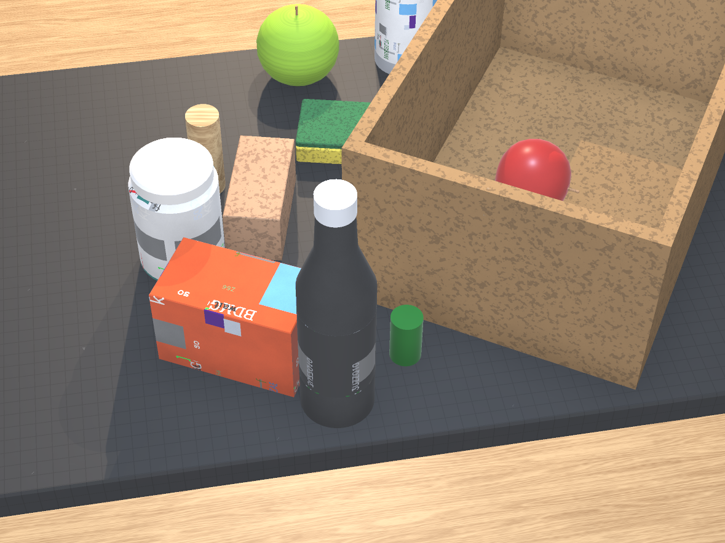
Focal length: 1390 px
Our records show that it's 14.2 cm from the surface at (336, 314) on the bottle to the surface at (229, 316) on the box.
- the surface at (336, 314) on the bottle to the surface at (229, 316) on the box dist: 14.2 cm.
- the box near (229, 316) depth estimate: 136.4 cm.
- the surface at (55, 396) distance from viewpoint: 142.6 cm.
